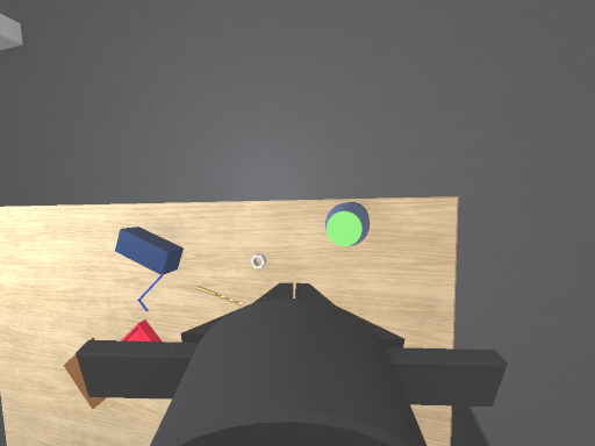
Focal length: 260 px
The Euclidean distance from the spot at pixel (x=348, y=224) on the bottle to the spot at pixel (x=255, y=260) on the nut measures 0.205 meters.
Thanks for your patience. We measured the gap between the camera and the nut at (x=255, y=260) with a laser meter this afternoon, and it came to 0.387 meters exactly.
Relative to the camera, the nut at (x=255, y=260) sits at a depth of 0.387 meters.
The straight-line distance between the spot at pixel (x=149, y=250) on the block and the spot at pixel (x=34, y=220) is 0.304 meters.
